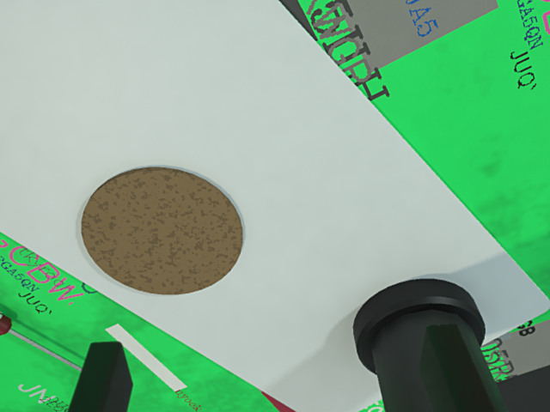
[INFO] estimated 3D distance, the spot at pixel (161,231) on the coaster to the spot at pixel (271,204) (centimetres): 6.9
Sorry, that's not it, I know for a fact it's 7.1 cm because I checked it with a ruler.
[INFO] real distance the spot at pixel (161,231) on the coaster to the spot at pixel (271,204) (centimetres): 7.1
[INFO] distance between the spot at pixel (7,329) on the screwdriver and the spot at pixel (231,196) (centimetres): 19.4
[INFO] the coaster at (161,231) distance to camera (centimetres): 33.2
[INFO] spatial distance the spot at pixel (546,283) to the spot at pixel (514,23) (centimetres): 20
